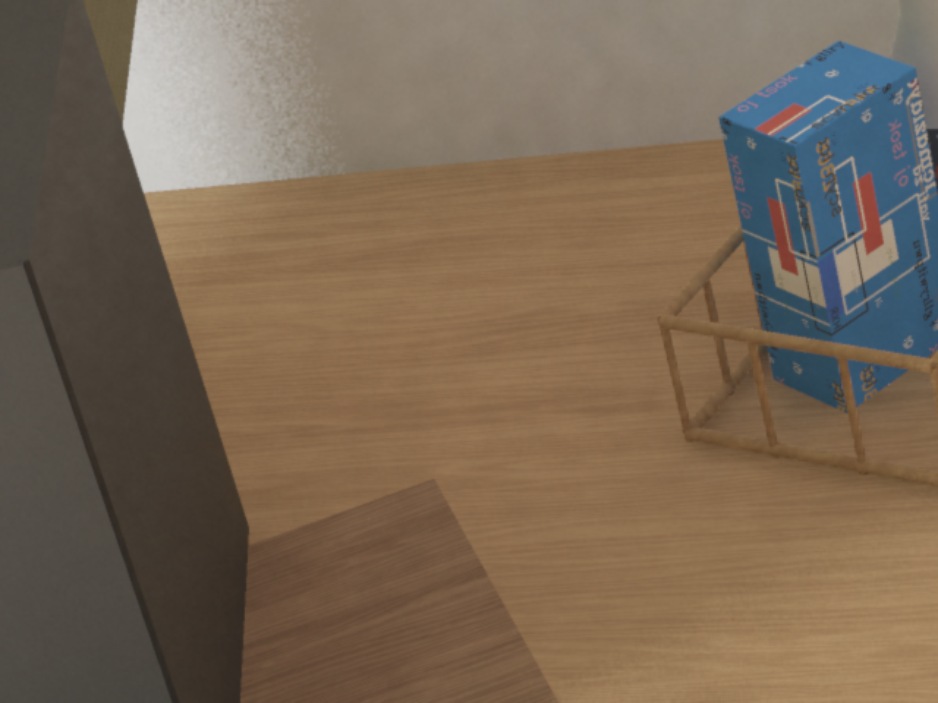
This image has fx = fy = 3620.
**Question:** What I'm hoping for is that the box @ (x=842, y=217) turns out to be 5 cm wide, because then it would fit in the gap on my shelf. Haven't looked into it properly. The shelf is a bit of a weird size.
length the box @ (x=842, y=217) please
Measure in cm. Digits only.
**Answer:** 17

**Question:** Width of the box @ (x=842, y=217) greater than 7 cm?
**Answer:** Yes

